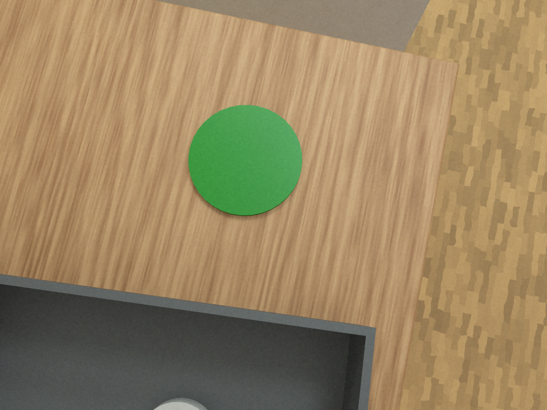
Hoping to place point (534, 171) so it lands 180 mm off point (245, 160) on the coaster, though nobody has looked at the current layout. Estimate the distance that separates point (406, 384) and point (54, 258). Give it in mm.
~895 mm
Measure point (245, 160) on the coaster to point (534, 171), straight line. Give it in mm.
~978 mm
